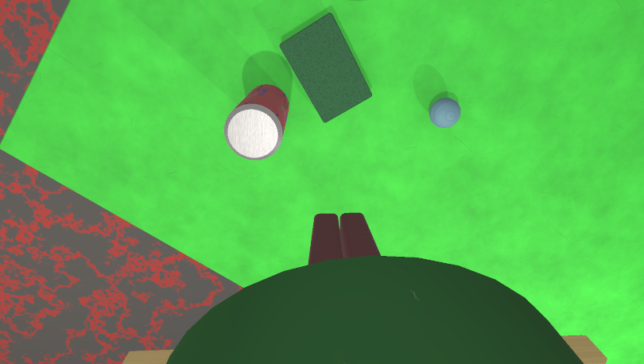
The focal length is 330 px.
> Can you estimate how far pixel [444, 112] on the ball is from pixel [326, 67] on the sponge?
Around 15.2 cm.
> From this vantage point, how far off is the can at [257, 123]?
Around 29.6 cm.
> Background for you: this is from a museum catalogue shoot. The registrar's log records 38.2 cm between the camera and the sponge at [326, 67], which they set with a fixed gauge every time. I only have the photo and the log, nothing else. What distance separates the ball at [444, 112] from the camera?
Around 39.9 cm.
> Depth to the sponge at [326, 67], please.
38.2 cm.
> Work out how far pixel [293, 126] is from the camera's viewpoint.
Around 43.4 cm.
